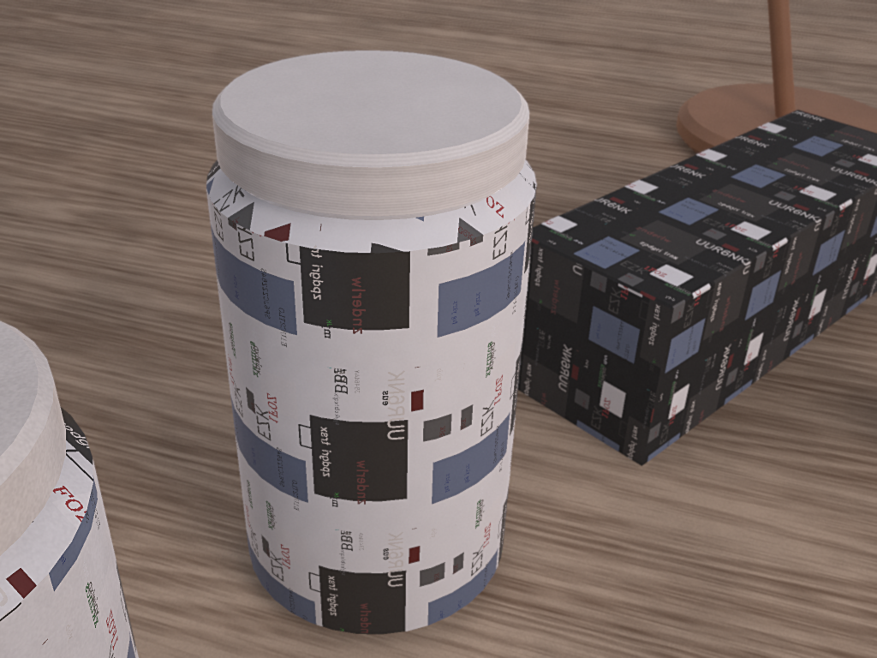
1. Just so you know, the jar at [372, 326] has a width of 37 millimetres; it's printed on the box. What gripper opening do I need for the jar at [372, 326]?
37 millimetres
